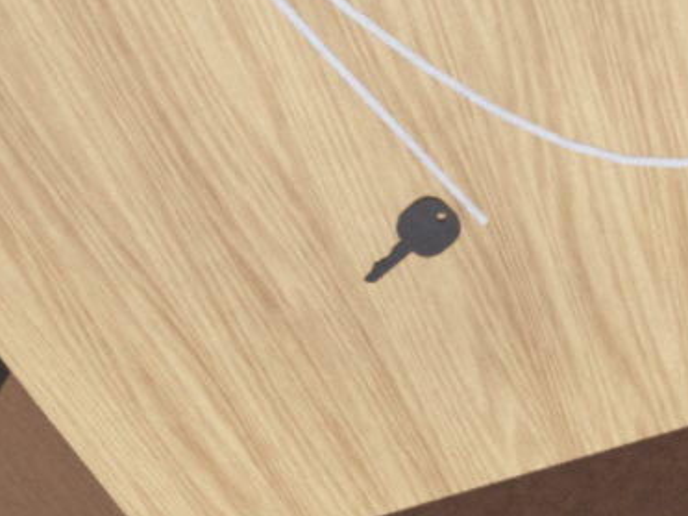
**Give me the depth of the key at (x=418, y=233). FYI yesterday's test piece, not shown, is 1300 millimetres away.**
Looks like 350 millimetres.

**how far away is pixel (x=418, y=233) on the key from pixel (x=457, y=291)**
Just about 34 millimetres.

